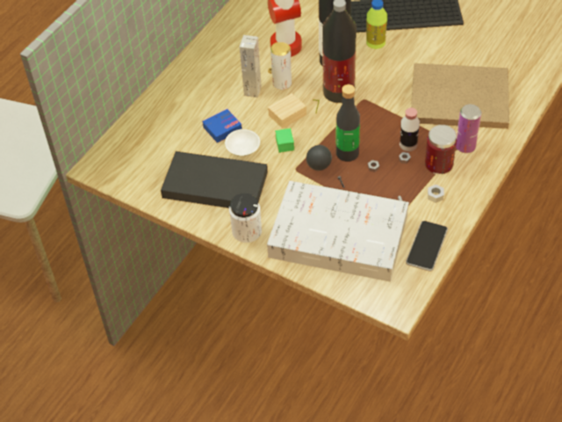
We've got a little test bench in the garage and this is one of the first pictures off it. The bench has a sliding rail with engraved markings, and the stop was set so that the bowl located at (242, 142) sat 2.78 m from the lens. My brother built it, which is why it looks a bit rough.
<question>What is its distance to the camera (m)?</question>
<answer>2.78 m</answer>
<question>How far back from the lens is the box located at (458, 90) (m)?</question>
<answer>Around 2.84 m</answer>
